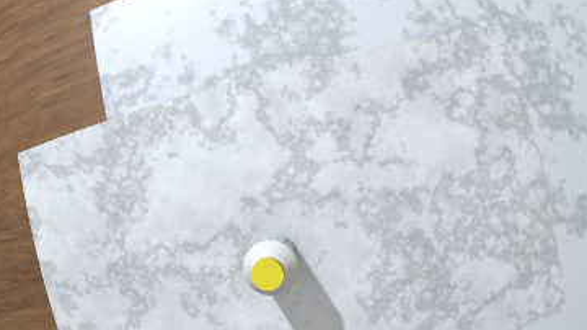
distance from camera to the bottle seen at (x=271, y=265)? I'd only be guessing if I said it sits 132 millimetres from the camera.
about 380 millimetres
